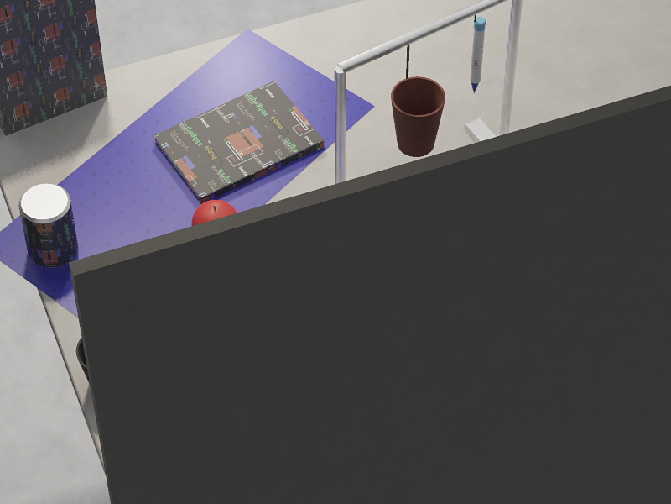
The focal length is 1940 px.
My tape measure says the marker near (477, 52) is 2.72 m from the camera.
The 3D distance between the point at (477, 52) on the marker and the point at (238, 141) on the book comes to 0.44 m.
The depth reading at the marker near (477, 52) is 2.72 m.
